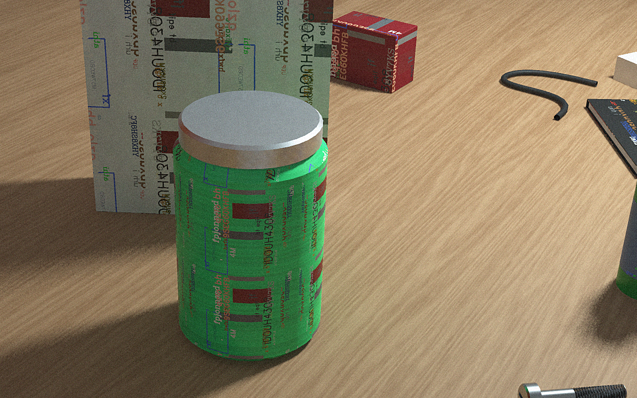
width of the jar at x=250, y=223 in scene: 8.6 centimetres
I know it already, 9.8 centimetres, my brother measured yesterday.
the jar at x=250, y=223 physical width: 9.8 centimetres
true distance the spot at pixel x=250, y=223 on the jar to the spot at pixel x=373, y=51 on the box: 53.4 centimetres
